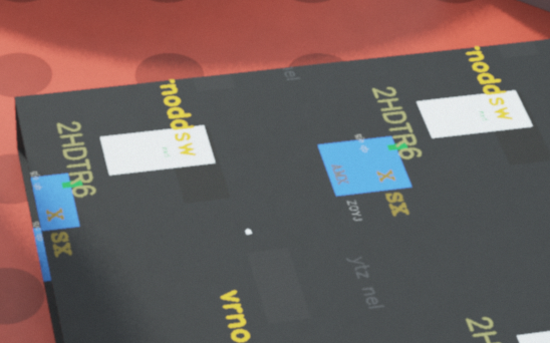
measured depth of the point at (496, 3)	56 centimeters
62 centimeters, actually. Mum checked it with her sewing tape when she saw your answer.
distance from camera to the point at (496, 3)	62 centimeters
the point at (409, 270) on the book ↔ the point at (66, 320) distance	9.1 centimeters
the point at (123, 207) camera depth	51.2 centimeters
